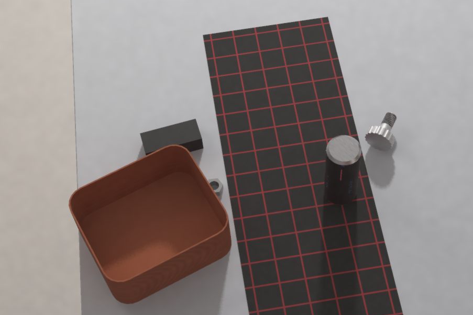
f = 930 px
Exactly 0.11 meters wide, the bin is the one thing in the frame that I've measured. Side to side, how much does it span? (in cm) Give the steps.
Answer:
True size ≈ 11.0 cm (your figure)
No estimate is needed, so the answer is 11.0 cm.
